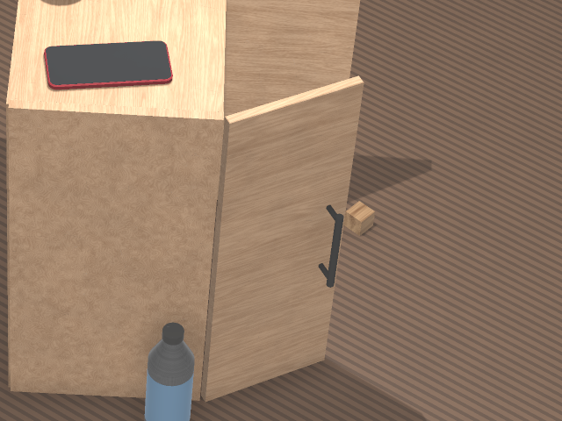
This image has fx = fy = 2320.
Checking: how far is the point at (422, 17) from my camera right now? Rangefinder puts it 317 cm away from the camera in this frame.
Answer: 317 cm
